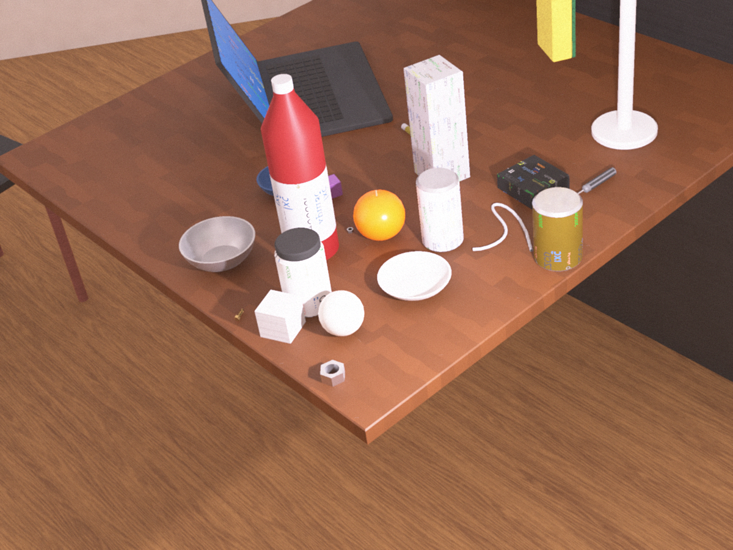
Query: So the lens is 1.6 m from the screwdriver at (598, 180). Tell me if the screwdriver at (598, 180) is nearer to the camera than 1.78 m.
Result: Yes
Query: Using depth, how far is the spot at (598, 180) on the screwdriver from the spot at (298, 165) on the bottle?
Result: 0.44 m
